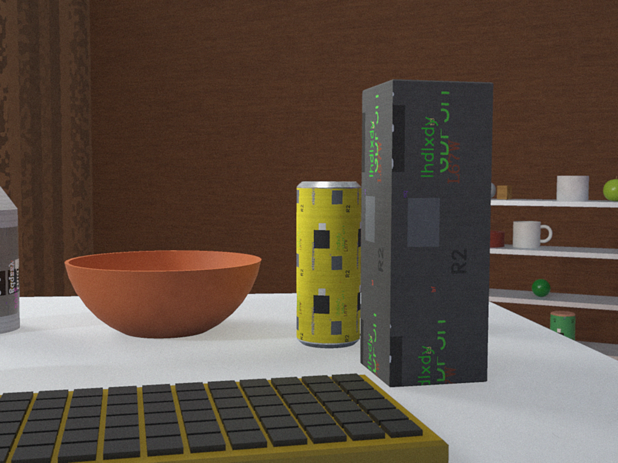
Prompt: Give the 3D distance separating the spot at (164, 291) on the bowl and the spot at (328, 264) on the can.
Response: 13.2 cm

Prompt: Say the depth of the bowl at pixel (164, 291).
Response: 62.2 cm

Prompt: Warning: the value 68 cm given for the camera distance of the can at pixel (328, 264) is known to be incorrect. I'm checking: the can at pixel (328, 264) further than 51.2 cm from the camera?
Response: yes

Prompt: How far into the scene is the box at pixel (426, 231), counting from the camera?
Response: 51.2 cm

